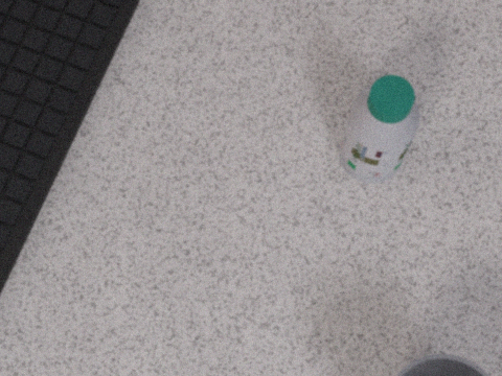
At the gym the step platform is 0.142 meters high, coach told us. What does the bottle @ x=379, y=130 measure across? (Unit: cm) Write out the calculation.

Distance ≈ 88.7 cm
Edges: (348, 118), (411, 139)
Size in the image = √((411 − 348)² + (139 − 118)²) = 66 px
Focal length ≈ 1300 px
True size = distance × size in the image ÷ focal length = 88.7 × 66 ÷ 1300 = 4.5 cm
